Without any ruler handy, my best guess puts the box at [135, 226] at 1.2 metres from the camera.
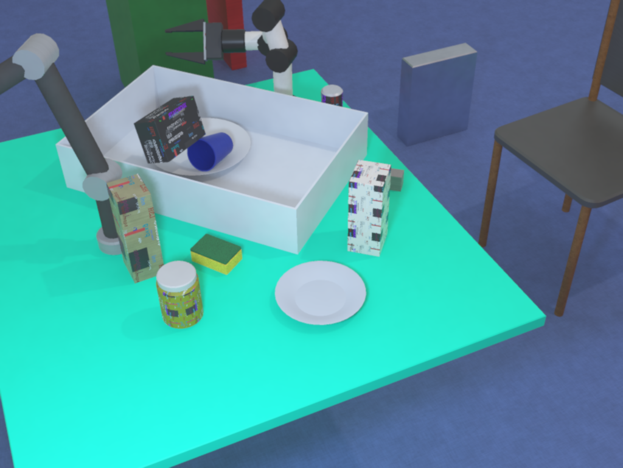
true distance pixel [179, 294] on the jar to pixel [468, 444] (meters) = 1.05
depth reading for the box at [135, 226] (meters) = 1.54
